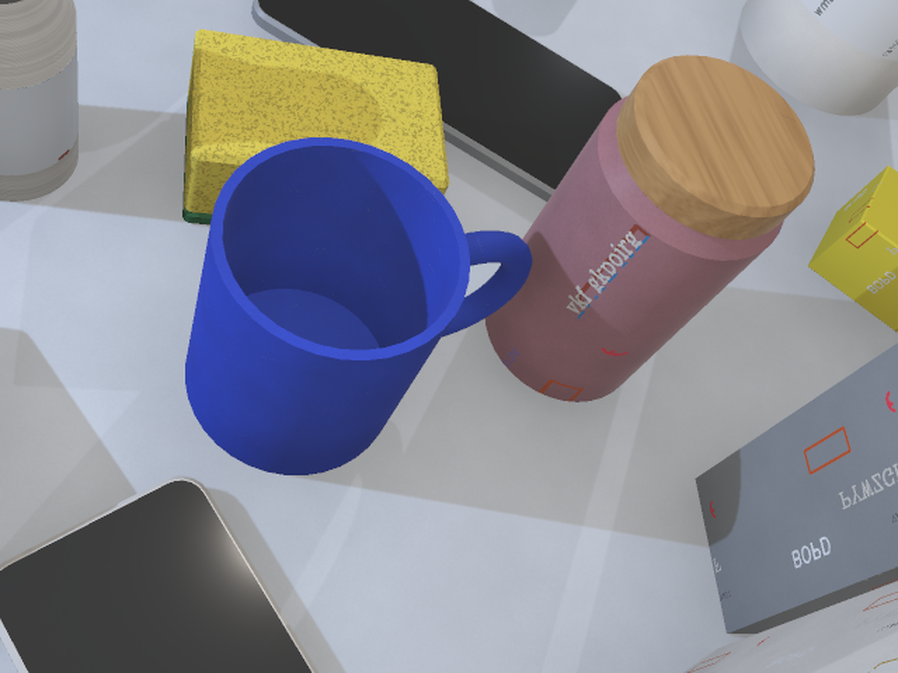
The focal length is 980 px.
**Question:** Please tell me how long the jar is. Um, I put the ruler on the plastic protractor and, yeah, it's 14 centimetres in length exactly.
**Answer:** Approximately 13 centimetres.

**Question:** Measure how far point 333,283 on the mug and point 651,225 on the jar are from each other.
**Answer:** Approximately 11.9 centimetres.

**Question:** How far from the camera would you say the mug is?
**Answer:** Approximately 34.3 centimetres.

